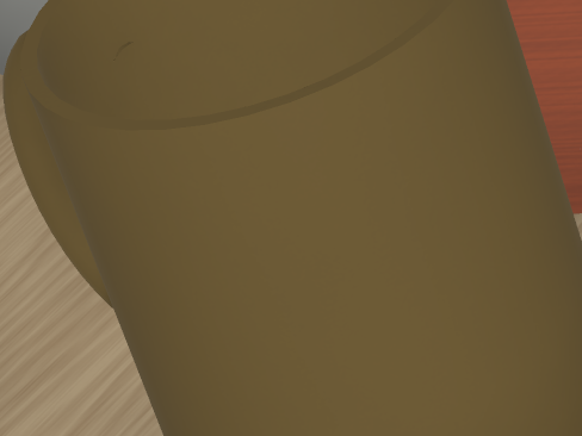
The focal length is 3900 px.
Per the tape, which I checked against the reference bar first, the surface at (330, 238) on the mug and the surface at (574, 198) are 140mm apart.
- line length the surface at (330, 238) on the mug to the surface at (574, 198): 140mm
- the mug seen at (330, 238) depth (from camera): 641mm
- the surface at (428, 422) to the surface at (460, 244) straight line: 32mm
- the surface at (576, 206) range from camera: 773mm
